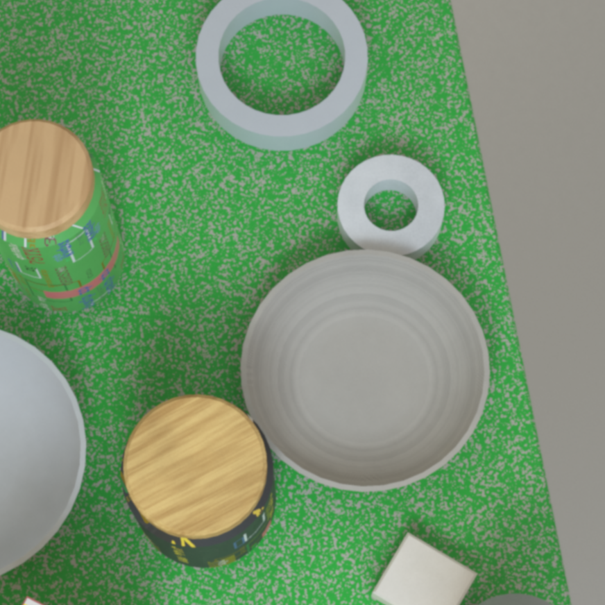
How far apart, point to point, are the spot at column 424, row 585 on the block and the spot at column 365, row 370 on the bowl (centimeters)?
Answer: 13.1 cm
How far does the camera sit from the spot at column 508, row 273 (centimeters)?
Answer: 176.9 cm
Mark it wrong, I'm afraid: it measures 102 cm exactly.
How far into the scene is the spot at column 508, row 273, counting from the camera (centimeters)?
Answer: 102 cm
